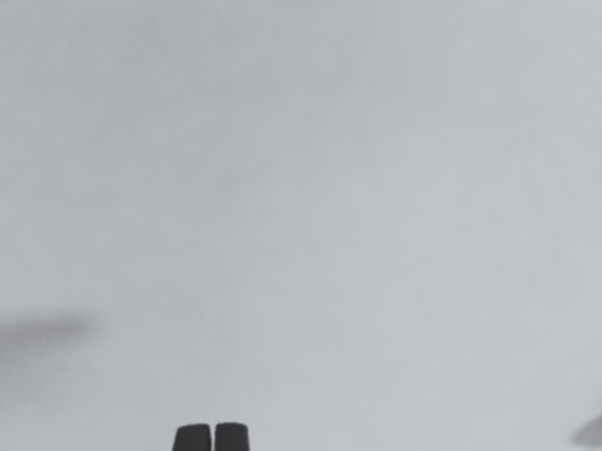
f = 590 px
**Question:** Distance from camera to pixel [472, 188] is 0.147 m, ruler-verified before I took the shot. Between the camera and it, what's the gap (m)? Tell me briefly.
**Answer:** The distance between the lens and pixel [472, 188] is 0.147 m.

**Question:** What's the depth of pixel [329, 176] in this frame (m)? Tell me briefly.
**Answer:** The z-distance from the camera to pixel [329, 176] is 0.143 m.

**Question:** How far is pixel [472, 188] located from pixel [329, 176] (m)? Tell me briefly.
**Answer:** Measured in 3D, the distance from pixel [472, 188] to pixel [329, 176] is 0.035 m.

